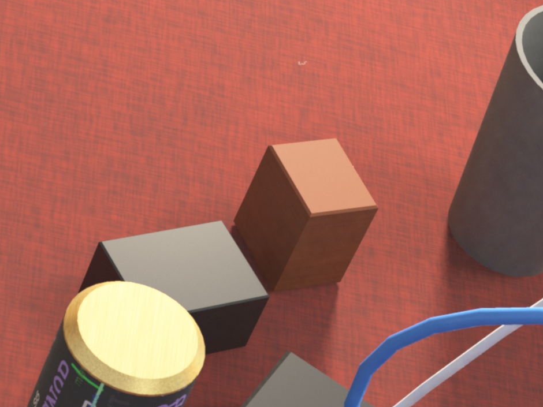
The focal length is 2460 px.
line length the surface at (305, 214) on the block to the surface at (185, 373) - 22 cm
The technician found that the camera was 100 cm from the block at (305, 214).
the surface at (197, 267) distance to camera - 98 cm
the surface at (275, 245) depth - 102 cm
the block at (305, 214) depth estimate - 100 cm
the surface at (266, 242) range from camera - 103 cm
